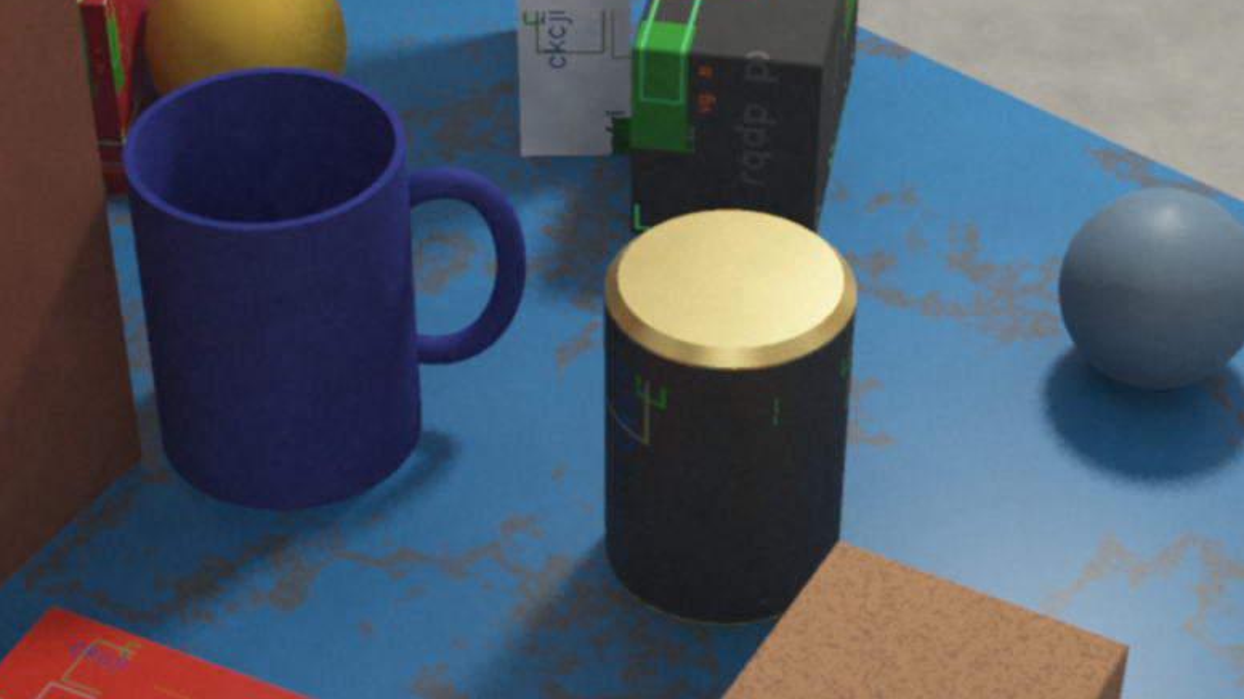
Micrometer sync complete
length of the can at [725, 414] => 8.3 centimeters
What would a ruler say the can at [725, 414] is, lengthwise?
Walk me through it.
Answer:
Actual size ≈ 8.3 cm (given)
There's nothing to calculate: the length is 8.3 cm.
